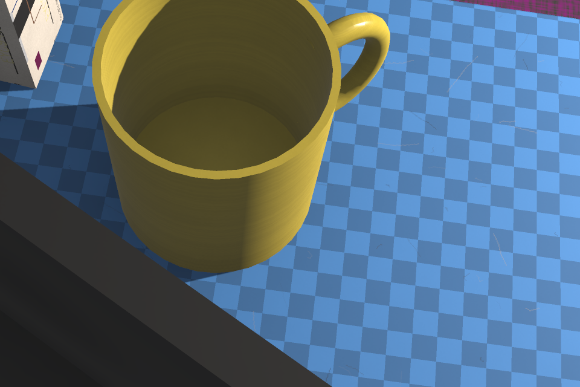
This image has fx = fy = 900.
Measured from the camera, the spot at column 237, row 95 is 40 cm away.
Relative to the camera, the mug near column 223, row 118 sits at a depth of 40 cm.
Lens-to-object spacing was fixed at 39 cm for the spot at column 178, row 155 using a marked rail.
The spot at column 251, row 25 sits 35 cm from the camera.
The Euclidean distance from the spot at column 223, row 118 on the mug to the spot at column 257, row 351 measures 22 cm.
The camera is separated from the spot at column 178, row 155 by 39 cm.
